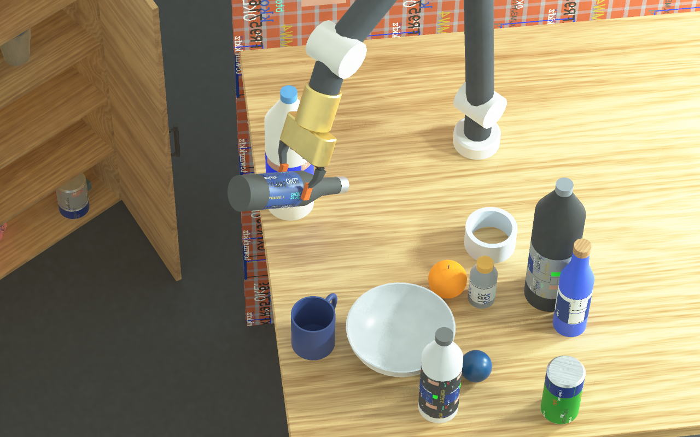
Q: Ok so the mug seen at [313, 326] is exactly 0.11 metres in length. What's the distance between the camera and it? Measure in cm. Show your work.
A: Physical size: about 11.0 cm (from the question)
Edges: (314, 296), (314, 360)
Size in the image = 360 - 296 = 64 px
Focal length: about 2090 px
Depth = focal length * physical size / size in the image = 2090 * 11.0 / 64 = 359.2 cm
